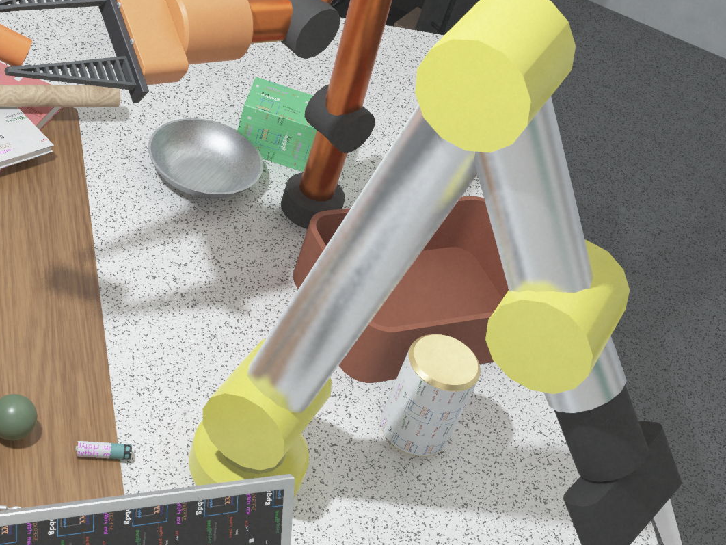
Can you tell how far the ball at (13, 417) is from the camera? 1.241 metres
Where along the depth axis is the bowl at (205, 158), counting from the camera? 1.634 metres
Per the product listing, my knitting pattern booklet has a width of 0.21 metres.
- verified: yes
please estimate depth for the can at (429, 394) 1.327 metres
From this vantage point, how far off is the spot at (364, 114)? 1.501 metres
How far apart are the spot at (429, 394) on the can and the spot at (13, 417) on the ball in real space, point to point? 0.39 metres
